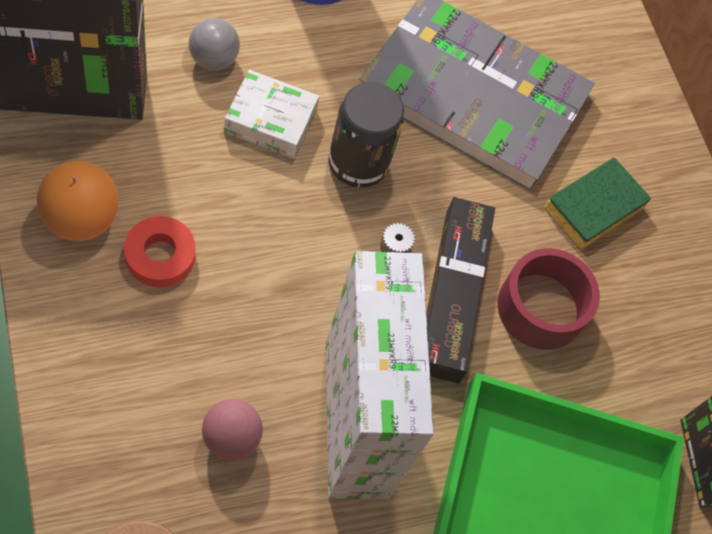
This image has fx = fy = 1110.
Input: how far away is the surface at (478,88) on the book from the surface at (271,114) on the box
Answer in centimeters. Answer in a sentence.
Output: They're about 23.7 cm apart.
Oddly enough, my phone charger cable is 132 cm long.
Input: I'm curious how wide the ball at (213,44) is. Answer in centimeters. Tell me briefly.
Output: The ball at (213,44): about 5.5 cm.
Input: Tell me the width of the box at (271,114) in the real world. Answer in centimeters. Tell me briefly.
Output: About 8.5 cm.
